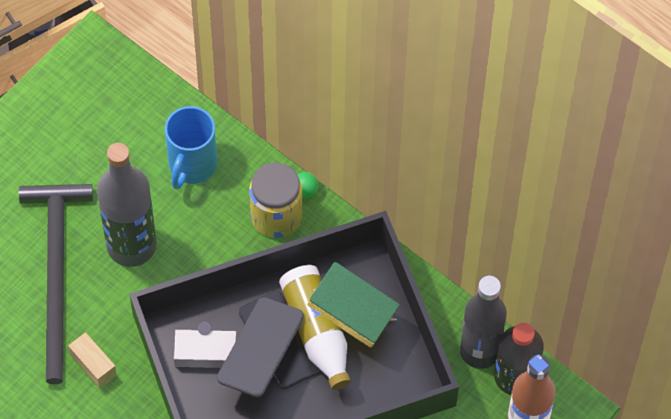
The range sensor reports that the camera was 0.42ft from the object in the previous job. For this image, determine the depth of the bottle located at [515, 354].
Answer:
12.2ft
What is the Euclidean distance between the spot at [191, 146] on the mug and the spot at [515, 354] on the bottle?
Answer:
2.1ft
